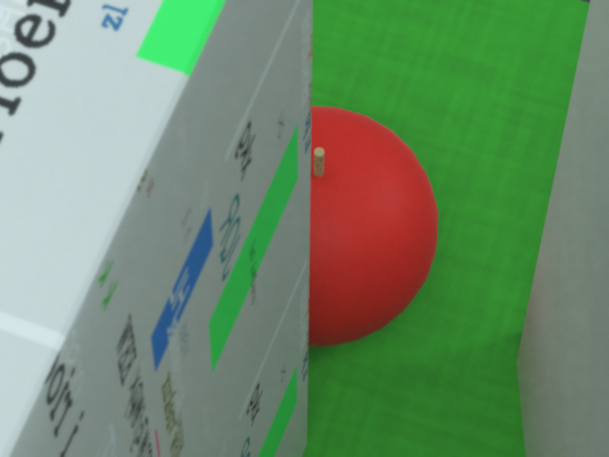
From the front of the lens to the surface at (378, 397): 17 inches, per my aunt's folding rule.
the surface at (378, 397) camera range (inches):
17
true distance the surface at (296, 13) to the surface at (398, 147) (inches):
5.1
